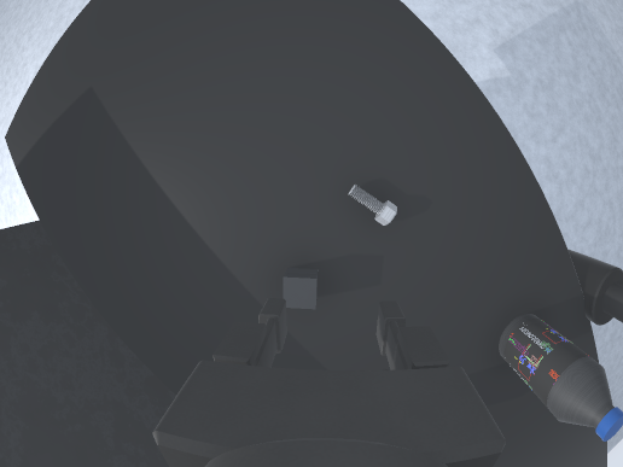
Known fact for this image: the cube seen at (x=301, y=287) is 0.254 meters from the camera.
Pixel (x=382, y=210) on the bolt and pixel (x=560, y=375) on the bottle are 0.235 meters apart.
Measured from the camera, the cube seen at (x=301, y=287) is 0.254 meters away.
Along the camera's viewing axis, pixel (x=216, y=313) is 0.296 meters out.
